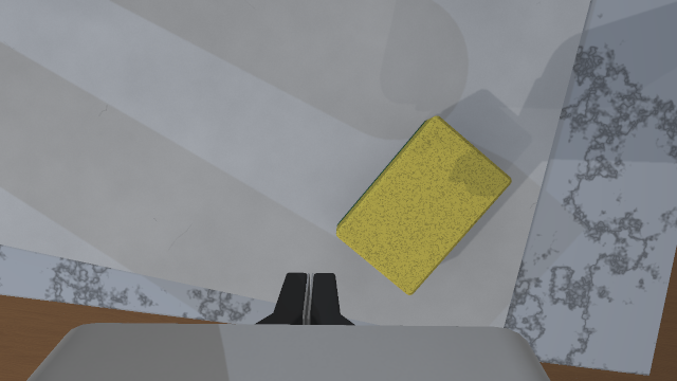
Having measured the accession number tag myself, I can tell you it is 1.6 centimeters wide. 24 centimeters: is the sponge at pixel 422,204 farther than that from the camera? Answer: No.
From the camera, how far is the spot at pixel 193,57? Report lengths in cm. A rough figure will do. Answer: Relative to the camera, the spot at pixel 193,57 sits at a depth of 22 centimeters.
